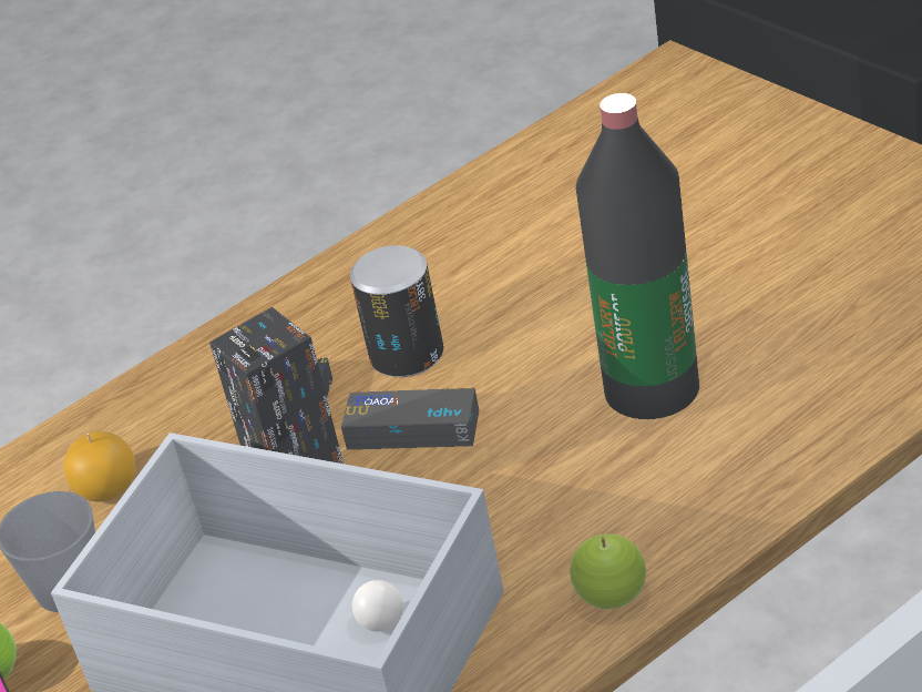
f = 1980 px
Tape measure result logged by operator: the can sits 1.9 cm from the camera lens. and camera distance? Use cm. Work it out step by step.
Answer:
1.9 cm can't be right, so I'll go by the picture.
Physical span ≈ 12.6 cm
Endpoints: (383, 247), (411, 375)
Span in the image = sqrt((411 - 383)^2 + (375 - 247)^2) = 131 px
Depth = focal length * physical span / span in the image = 1980 * 12.6 / 131 = 190.4 cm
